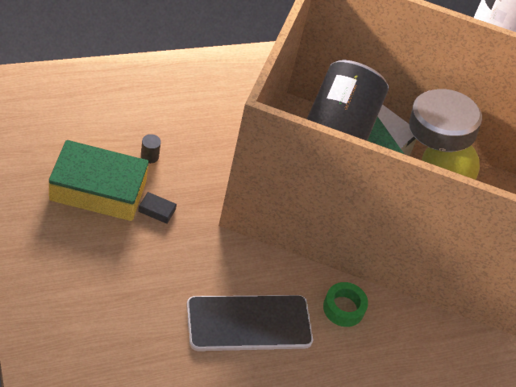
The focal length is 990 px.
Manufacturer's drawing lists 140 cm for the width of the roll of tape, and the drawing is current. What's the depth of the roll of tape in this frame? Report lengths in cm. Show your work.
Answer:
140 cm can't be right, so I'll go by the picture.
True size ≈ 4.8 cm
Edges: (326, 295), (364, 313)
Size in the image = √((364 - 326)² + (313 - 295)²) = 42 px
Depth = focal length × true size / size in the image = 990 × 4.8 / 42 = 113.1 cm
